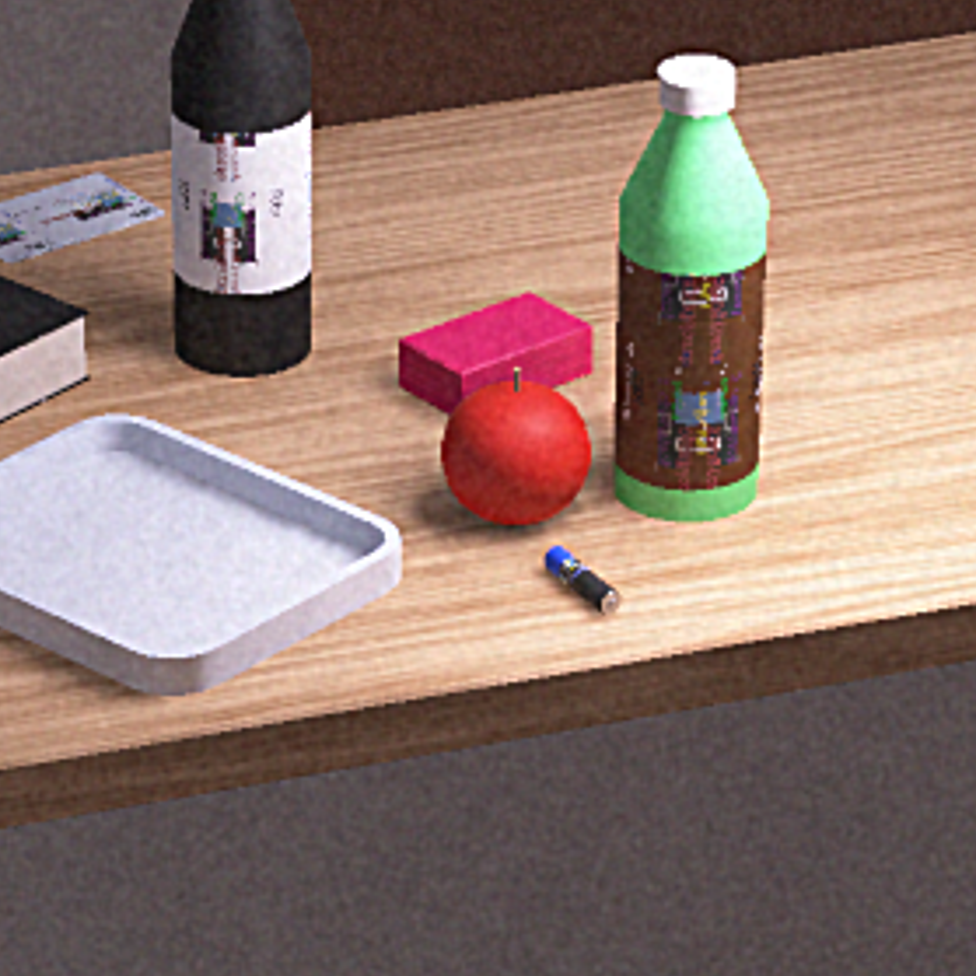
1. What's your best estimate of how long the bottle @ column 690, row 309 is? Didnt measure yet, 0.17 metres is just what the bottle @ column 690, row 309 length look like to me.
Approximately 0.2 metres
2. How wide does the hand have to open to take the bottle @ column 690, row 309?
Approximately 0.06 metres
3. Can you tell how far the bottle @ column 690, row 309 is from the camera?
Approximately 2.62 metres
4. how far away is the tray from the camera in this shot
Approximately 2.65 metres
